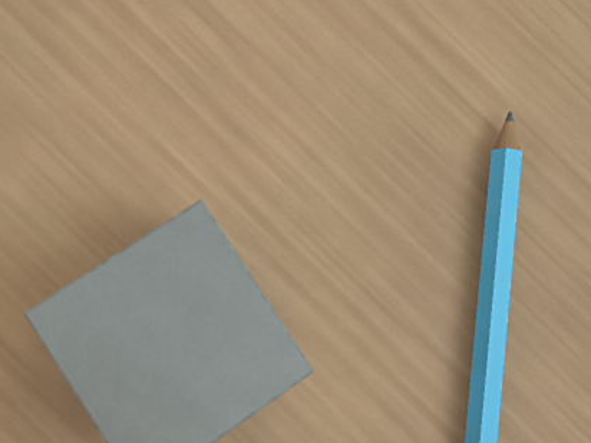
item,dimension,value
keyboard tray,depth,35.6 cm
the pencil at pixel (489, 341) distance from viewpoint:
17.9 cm.
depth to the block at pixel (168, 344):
13.2 cm.
